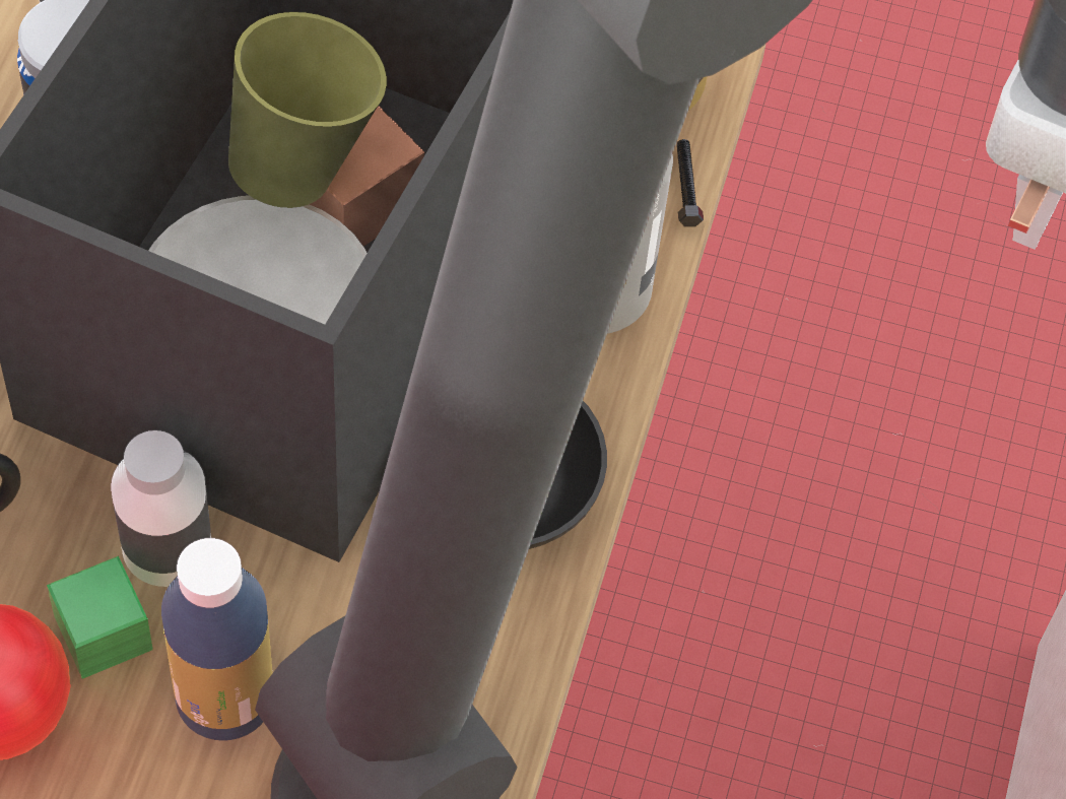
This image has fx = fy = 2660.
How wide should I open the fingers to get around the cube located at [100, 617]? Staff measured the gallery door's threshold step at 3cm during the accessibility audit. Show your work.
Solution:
Distance from the camera ≈ 135.6 cm
Edges: (62, 632), (139, 601)
Span in pixels = sqrt((139 - 62)^2 + (632 - 601)^2) = 83 px
Real span = distance from the camera * span in pixels / focal length = 135.6 * 83 / 2660 = 4.2 cm
